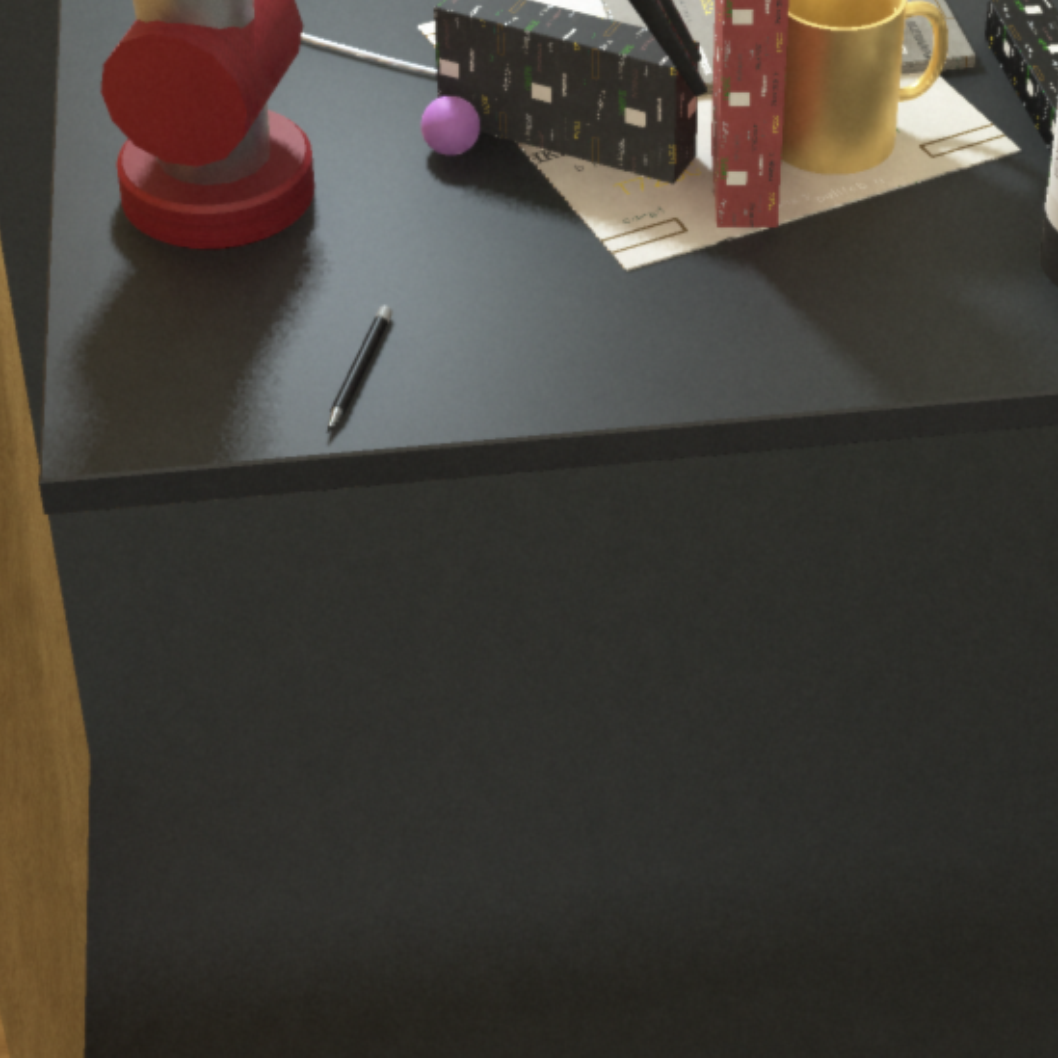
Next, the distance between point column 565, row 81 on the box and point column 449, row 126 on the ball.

0.08 m

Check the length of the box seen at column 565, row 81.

0.18 m

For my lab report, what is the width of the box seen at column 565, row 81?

0.1 m

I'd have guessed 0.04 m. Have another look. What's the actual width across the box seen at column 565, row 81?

0.1 m

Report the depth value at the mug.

1.76 m

